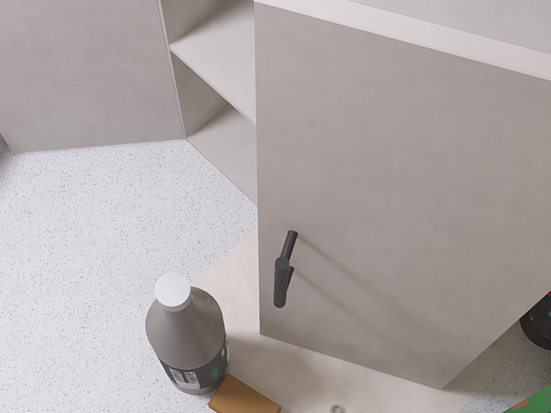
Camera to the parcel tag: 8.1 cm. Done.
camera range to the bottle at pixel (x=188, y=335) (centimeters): 77
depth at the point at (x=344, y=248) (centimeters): 64.7
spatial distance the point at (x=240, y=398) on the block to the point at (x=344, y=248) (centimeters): 35.7
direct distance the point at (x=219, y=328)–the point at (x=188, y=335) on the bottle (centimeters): 4.3
